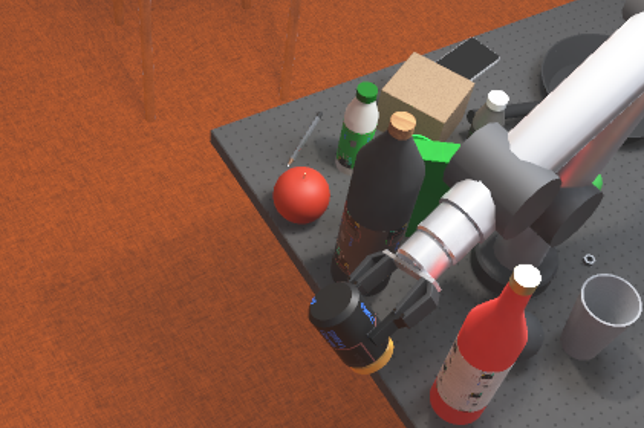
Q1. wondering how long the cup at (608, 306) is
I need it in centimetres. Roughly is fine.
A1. 13 cm

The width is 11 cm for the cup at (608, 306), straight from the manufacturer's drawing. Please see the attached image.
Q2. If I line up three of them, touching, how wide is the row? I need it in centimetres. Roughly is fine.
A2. 33 cm

